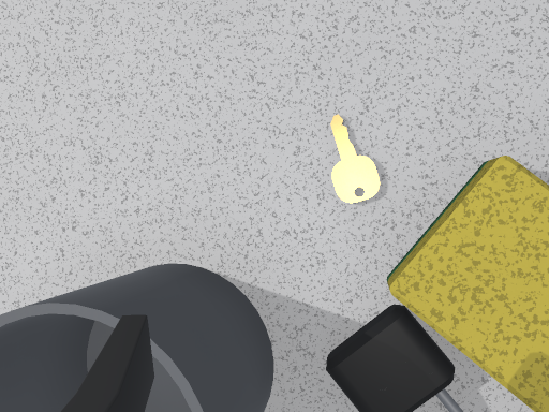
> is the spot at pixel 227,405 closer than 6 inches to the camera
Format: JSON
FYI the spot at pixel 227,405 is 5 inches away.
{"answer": true}
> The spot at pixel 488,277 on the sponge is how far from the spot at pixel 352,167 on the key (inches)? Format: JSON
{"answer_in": 2}
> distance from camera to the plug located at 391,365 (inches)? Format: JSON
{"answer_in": 6}
